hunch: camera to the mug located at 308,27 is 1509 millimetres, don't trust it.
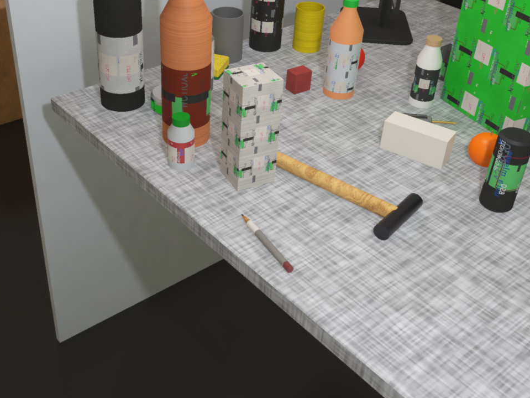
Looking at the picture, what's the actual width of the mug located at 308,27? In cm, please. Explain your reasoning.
Distance from the camera ≈ 156.1 cm
Opposite edges: (294, 26), (322, 28)
Size in pixels = sqrt((322 - 294)^2 + (28 - 26)^2) = 28 px
Focal length ≈ 680 px
True size = distance from the camera * size in pixels / focal length = 156.1 * 28 / 680 = 6.4 cm
